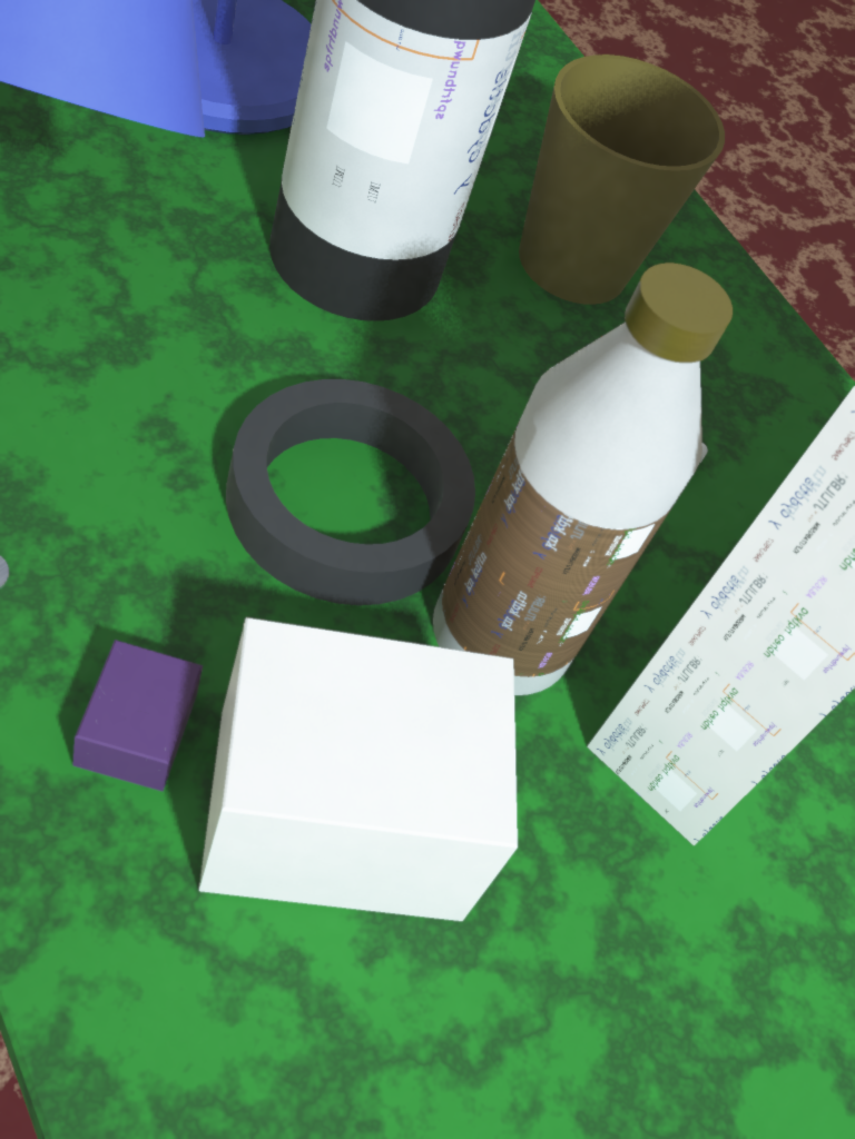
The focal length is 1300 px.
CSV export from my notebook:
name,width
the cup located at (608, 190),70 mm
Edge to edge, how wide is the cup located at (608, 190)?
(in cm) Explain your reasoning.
Actual span = 7.0 cm, as given
Answer: 7.0 cm
